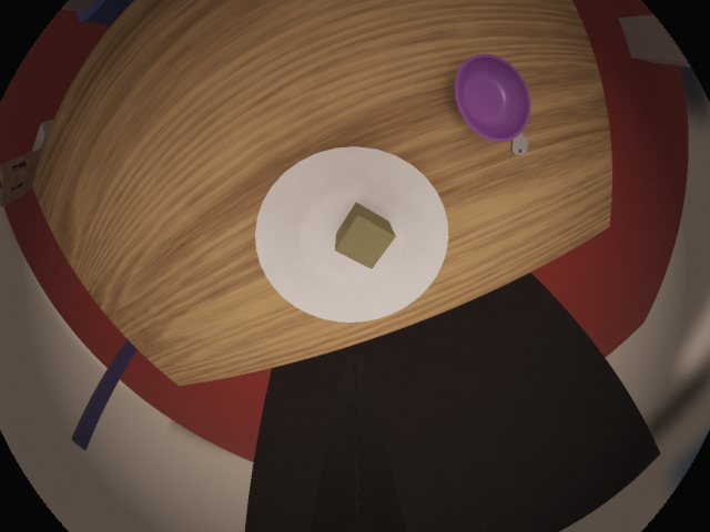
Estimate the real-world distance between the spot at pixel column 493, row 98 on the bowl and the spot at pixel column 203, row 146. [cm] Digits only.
27
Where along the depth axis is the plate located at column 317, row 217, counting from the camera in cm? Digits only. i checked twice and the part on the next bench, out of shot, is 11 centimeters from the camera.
22
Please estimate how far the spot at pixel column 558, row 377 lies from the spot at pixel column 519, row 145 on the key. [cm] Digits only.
47
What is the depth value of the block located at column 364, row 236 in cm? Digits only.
19
